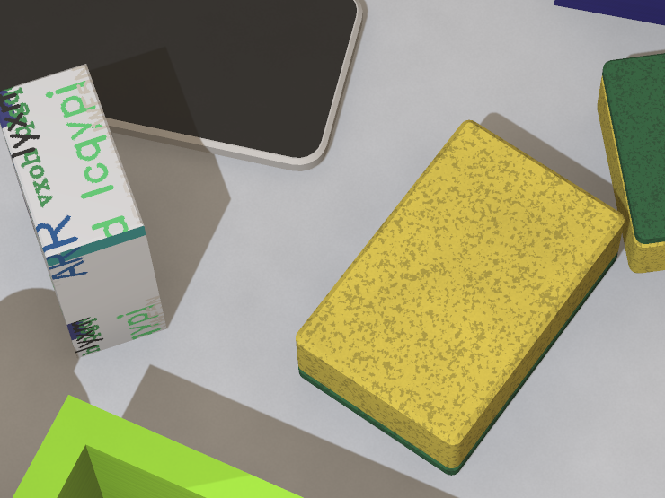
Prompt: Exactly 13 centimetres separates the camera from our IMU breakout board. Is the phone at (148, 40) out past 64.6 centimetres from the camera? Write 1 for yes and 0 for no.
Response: 1

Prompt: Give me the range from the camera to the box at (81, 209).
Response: 78.1 centimetres

